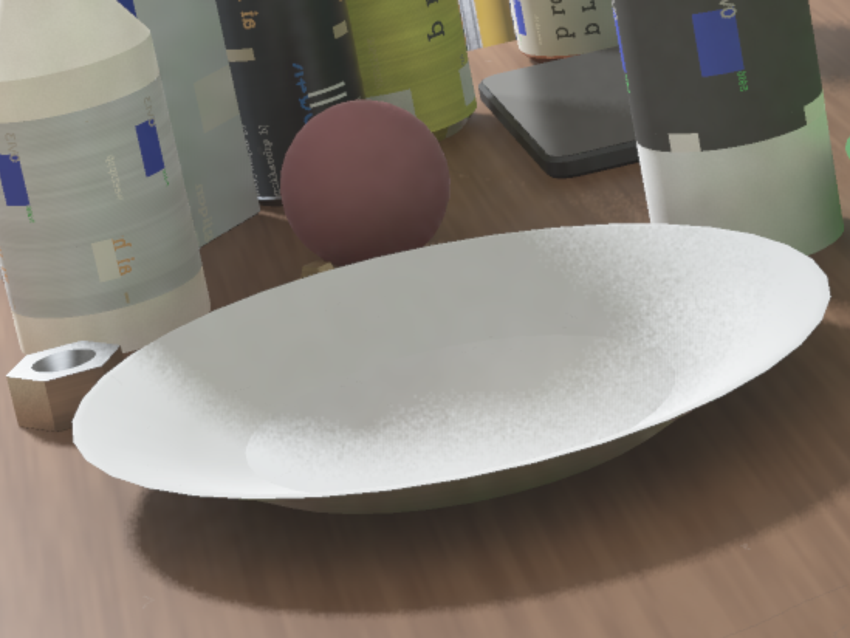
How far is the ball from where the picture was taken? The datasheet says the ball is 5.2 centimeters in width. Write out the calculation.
Physical span = 5.2 cm (given)
Edges: (281, 199), (444, 160)
Span in the image = √((444 − 281)² + (199 − 160)²) = 168 px
Focal length ≈ 3460 px
Depth = focal length × physical span ÷ span in the image = 3460 × 5.2 ÷ 168 = 107.1 cm
